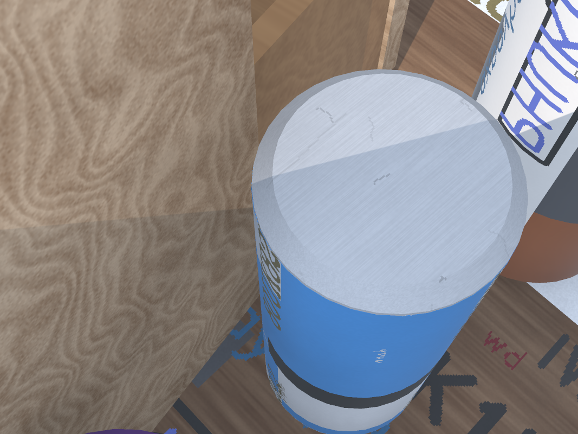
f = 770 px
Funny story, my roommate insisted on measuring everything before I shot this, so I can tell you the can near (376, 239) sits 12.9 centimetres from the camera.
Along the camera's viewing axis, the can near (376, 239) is 12.9 centimetres out.
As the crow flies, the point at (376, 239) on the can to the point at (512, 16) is 8.3 centimetres.
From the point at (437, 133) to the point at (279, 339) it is 6.4 centimetres.
